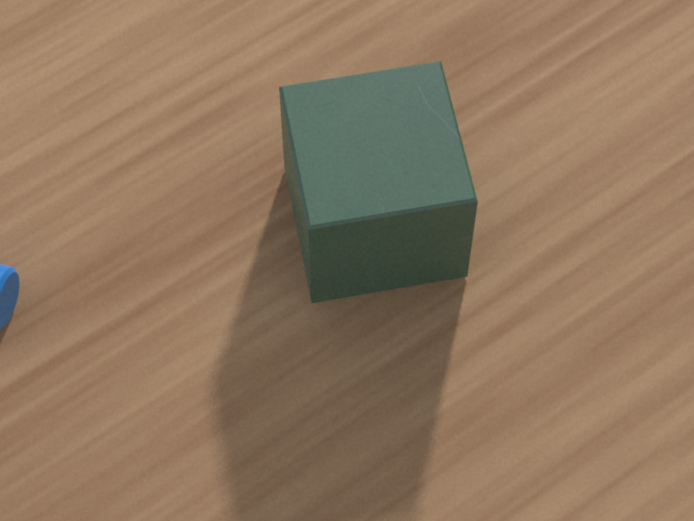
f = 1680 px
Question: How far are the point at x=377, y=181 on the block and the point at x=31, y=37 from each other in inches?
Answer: Roughly 4.9 inches.

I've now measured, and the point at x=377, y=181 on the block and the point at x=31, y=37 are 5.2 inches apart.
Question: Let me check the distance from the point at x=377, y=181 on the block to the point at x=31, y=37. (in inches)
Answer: 5.2 inches.

